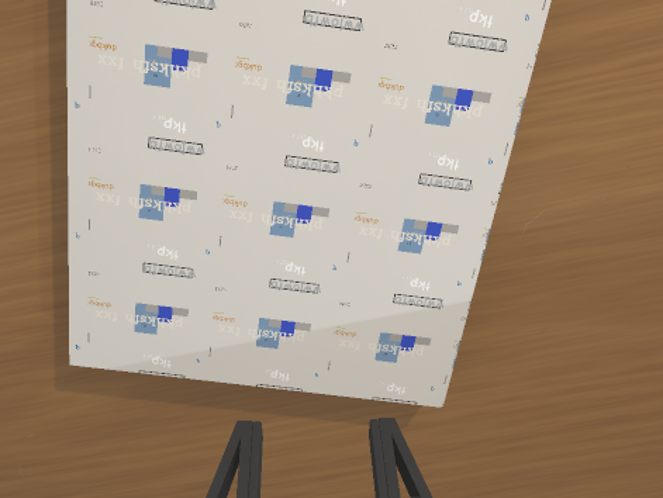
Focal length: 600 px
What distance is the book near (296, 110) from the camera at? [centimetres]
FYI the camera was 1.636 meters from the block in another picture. 22.2cm
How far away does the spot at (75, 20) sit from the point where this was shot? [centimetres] 20.7cm
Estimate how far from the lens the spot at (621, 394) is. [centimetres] 29.7cm
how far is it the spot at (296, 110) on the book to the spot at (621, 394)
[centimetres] 20.8cm
